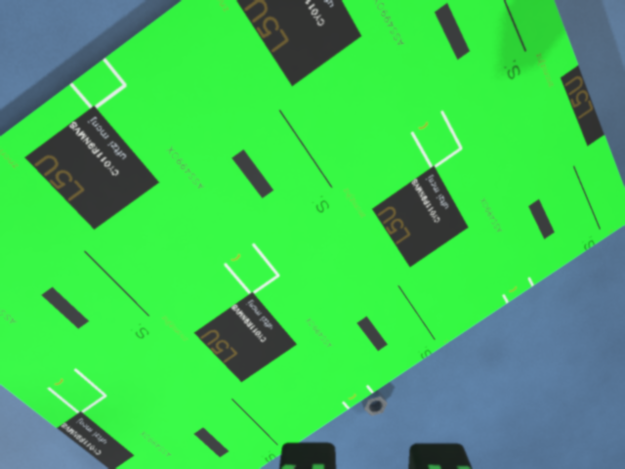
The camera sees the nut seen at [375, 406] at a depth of 0.21 m.
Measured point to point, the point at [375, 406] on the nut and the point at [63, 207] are 0.155 m apart.
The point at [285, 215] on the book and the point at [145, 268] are 0.051 m apart.
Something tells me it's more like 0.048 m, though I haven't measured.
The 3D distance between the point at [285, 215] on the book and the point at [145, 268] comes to 0.051 m.
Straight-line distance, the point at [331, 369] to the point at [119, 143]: 0.113 m.
